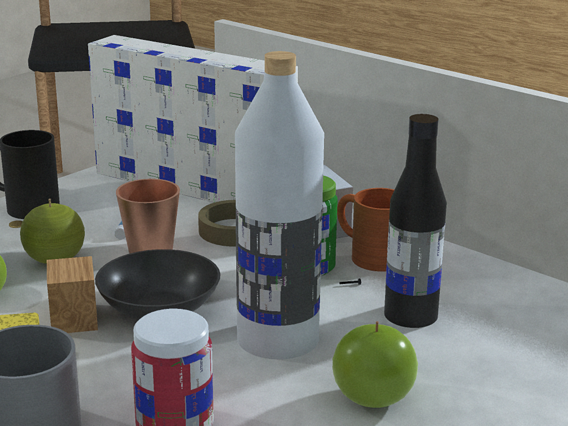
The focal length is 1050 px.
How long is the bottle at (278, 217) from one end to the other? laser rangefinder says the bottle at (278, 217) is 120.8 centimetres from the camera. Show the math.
Depth ≈ 120.8 cm (as stated)
Edge pixels: (279, 51), (279, 359)
Span in pixels = 359 − 51 = 308 px
Real span = depth × span in pixels ÷ focal length = 120.8 × 308 ÷ 1050 = 35.4 cm
